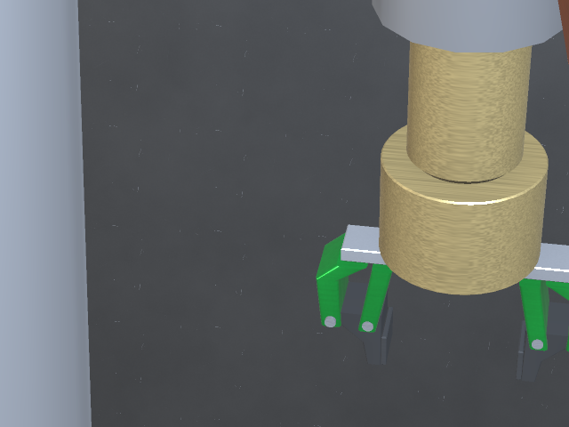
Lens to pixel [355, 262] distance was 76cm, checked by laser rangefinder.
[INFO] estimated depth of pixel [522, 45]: 65cm.
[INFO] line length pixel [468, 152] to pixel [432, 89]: 3cm.
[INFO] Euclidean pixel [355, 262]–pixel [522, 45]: 15cm.
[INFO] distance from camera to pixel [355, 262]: 76cm.
